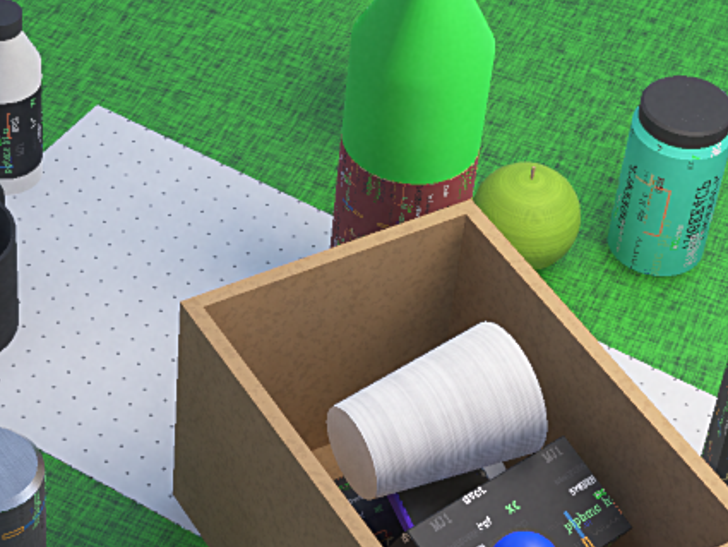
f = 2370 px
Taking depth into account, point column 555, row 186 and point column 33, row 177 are 0.37 m apart.
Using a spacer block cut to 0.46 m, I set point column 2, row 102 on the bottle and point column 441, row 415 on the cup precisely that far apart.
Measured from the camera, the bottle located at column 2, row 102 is 1.62 m away.
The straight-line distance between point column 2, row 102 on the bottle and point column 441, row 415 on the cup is 0.46 m.
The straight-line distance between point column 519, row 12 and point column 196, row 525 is 0.59 m.
